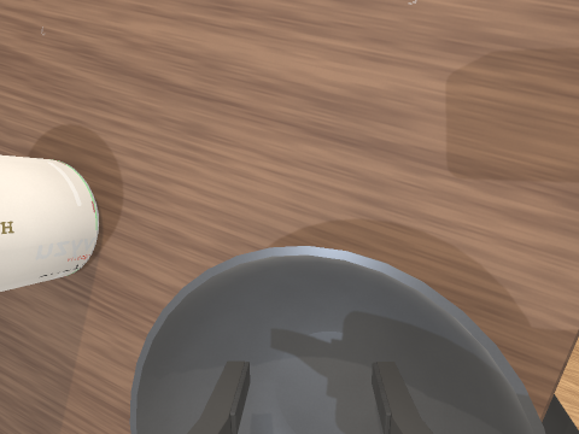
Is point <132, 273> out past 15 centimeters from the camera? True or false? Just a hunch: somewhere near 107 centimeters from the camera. true
